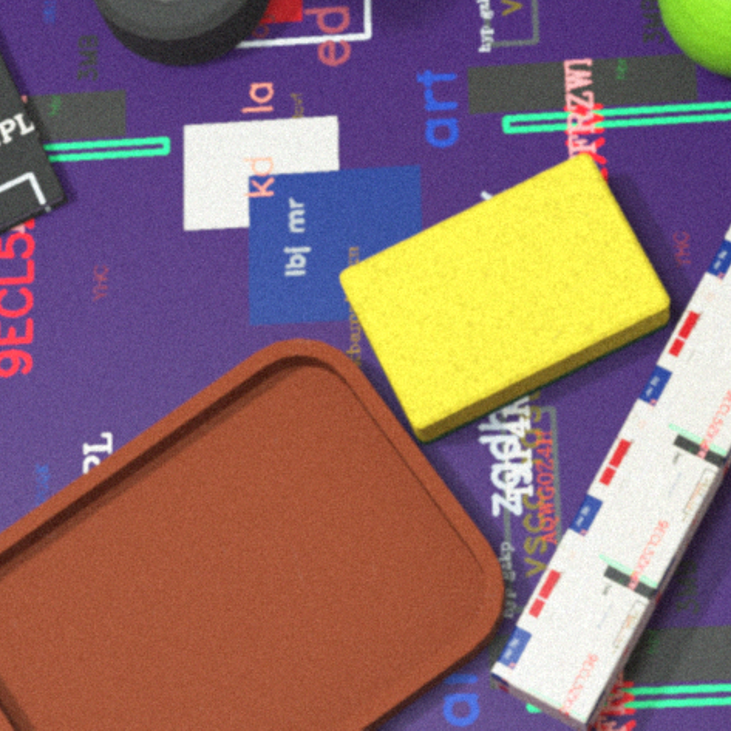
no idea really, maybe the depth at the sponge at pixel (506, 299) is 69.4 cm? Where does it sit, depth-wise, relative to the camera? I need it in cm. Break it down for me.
True span ≈ 11.3 cm
Opposite edges: (378, 361), (635, 235)
Span in the image = √((635 − 378)² + (361 − 235)²) = 286 px
Focal length ≈ 2420 px
Distance from the camera = focal length × true span ÷ span in the image = 2420 × 11.3 ÷ 286 = 95.6 cm
